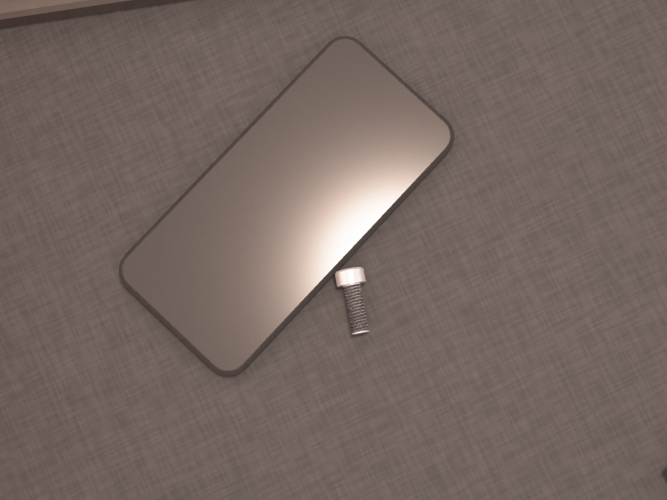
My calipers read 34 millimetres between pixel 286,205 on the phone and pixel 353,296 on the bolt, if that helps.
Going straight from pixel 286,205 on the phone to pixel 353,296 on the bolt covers 34 millimetres.
